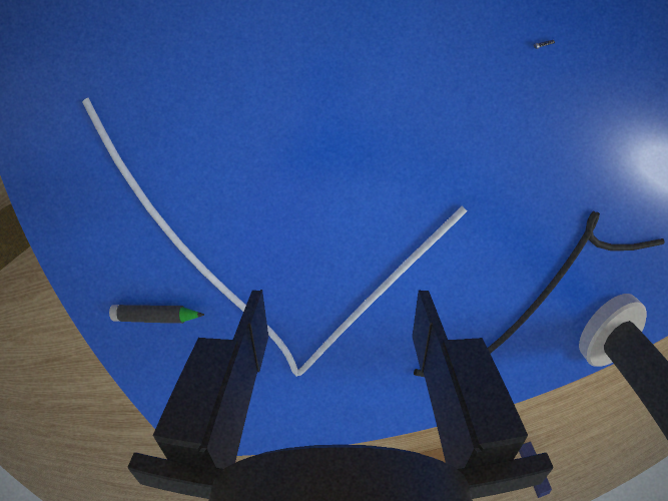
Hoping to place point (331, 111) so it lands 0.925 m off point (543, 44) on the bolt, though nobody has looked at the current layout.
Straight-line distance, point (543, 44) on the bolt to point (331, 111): 0.155 m.
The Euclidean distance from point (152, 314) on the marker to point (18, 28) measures 0.267 m.
